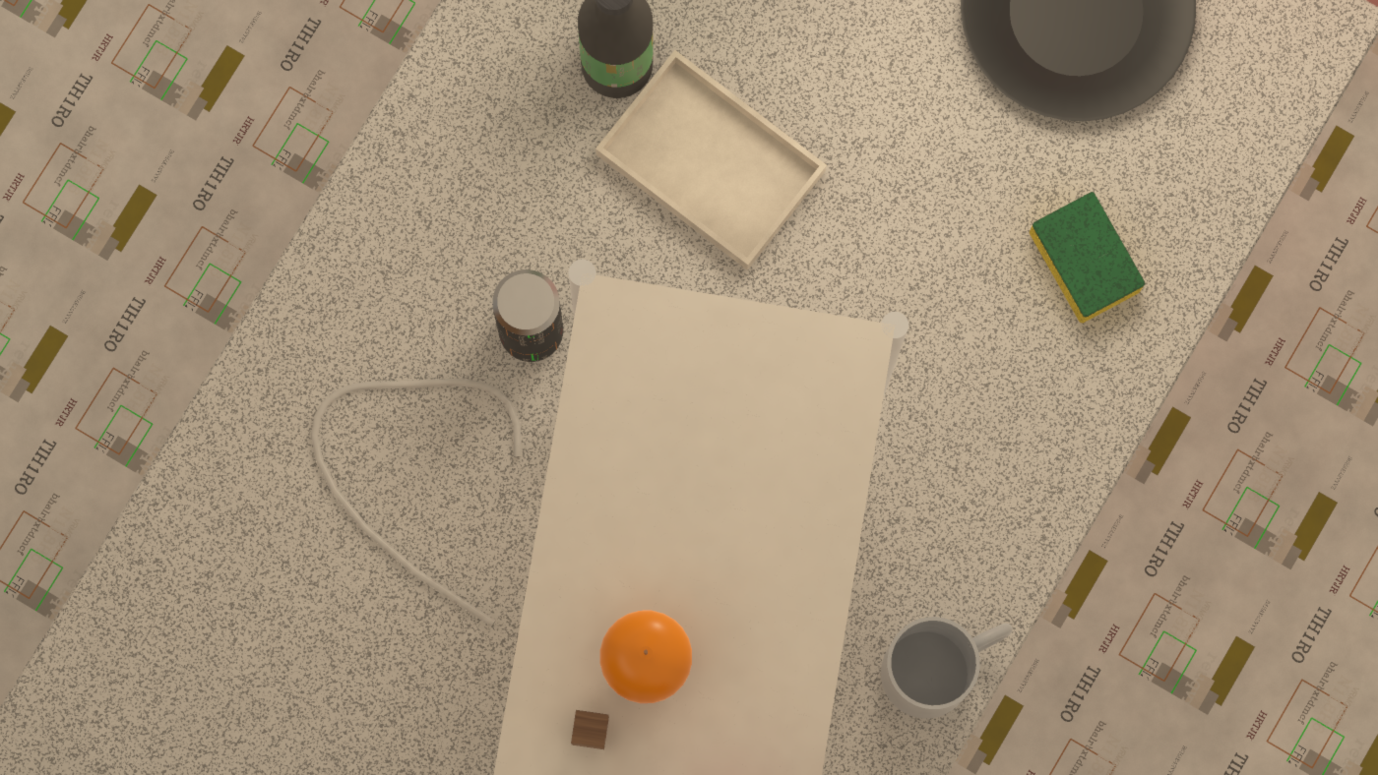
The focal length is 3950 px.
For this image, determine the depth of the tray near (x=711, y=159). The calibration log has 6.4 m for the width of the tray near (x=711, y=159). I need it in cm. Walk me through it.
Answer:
6.4 m can't be right, so I'll go by the picture.
Actual size ~ 11.3 cm
Edge pixels: (671, 211), (750, 107)
Size in pixels = sqrt((750 - 671)**2 + (211 - 107)**2) = 131 px
Distance from the camera = focal length * actual size / size in pixels = 3950 * 11.3 / 131 = 340.7 cm
